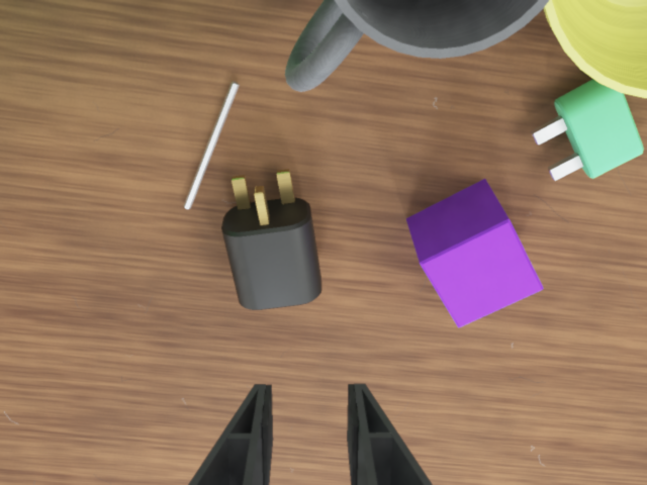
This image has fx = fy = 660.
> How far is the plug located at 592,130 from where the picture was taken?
roughly 302 millimetres
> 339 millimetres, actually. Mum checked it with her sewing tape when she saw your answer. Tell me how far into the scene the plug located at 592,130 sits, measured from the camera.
339 millimetres
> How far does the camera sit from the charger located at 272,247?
roughly 346 millimetres
